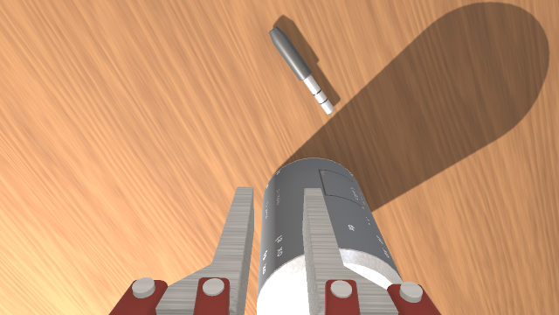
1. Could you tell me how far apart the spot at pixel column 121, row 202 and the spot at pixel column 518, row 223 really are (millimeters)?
311 mm
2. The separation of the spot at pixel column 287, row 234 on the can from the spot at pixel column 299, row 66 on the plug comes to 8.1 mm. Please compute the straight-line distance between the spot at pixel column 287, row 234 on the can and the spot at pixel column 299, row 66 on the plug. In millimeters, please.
Roughly 104 mm. The 8.1 mm figure must have the wrong number or unit.
